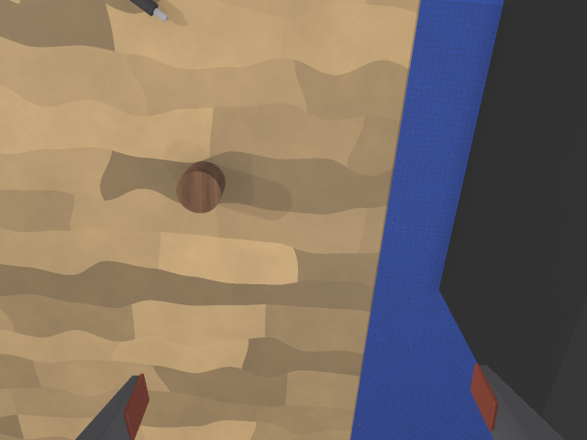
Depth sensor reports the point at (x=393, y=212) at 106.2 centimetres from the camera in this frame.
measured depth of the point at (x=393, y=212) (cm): 106.2
